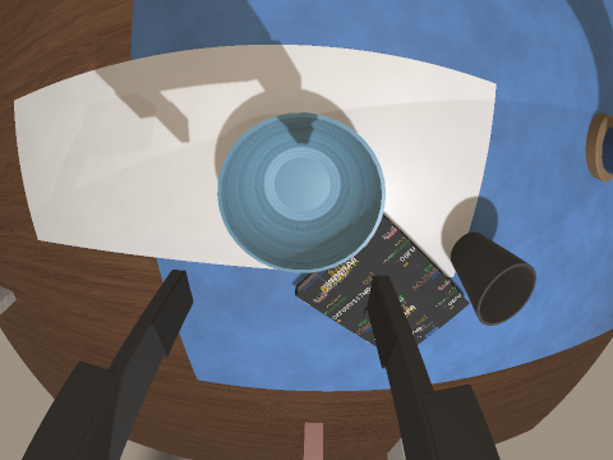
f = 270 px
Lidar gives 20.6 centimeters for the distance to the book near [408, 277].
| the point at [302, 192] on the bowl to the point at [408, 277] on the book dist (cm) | 10.8 |
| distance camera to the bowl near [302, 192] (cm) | 18.8 |
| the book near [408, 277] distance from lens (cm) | 20.6 |
